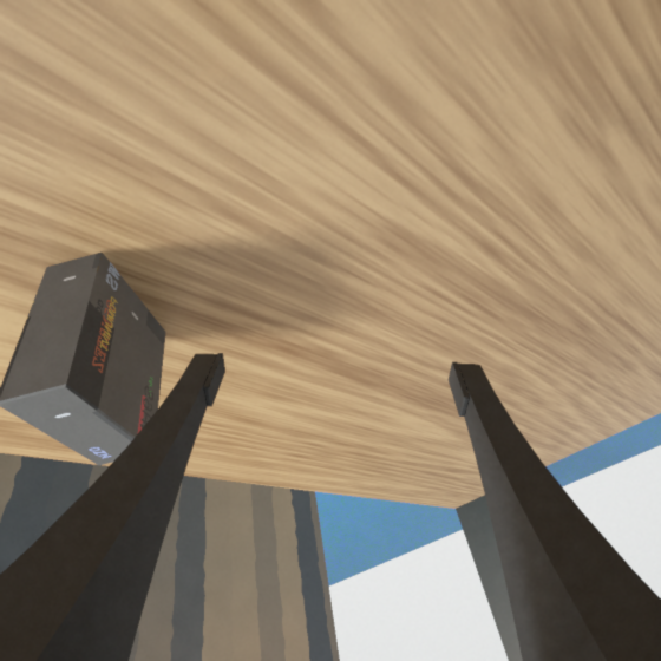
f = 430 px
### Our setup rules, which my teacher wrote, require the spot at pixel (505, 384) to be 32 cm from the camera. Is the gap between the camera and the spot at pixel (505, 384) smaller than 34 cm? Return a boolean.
false

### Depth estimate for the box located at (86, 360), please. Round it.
Around 18 cm.

